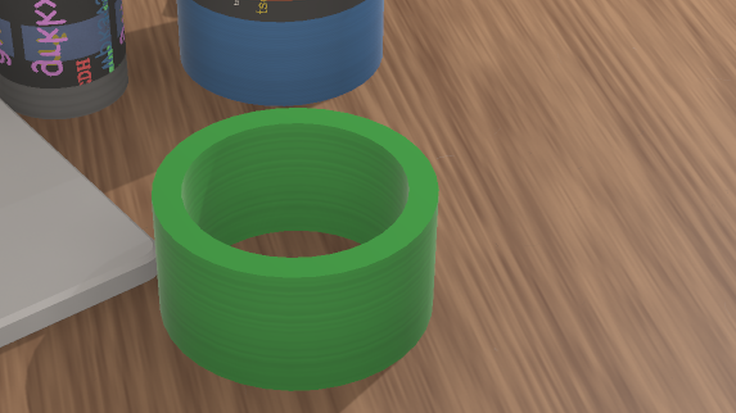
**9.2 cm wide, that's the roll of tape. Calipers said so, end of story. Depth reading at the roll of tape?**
51 cm.

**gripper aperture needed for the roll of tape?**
9.2 cm wide.

